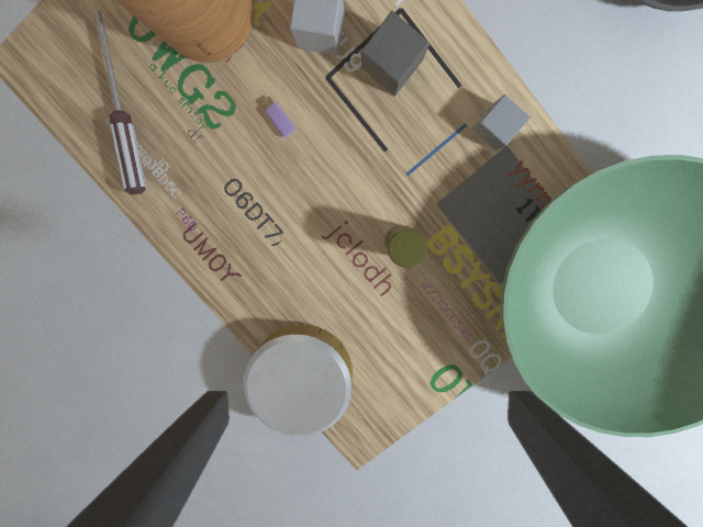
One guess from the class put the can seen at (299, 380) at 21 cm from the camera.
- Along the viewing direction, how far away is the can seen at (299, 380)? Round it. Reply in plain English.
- The z-distance from the camera to the can seen at (299, 380) is 29 cm.
